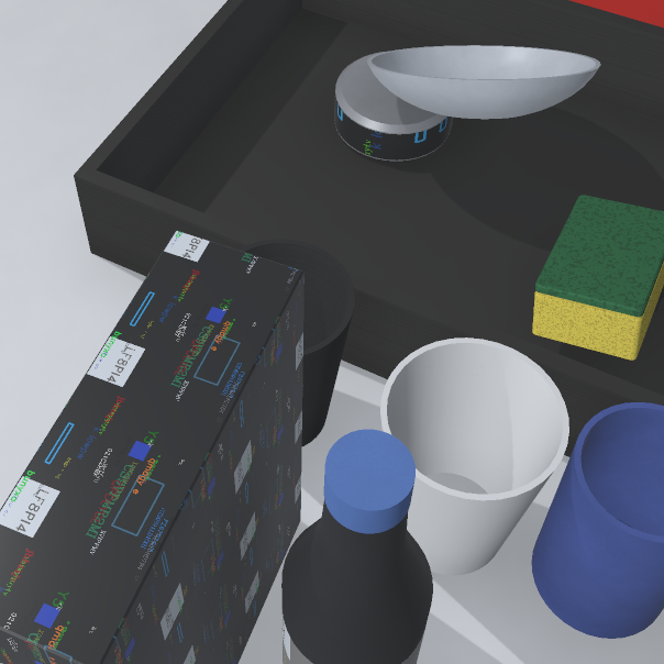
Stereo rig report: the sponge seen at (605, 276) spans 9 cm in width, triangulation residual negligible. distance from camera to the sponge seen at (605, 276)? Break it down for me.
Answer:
Physical size ≈ 9.0 cm (from the question)
Endpoints: (547, 259), (661, 289)
Apparent size = √((661 − 547)² + (289 − 259)²) = 118 px
Focal length ≈ 1080 px
Depth = focal length × physical size / apparent size = 1080 × 9.0 / 118 = 82.4 cm
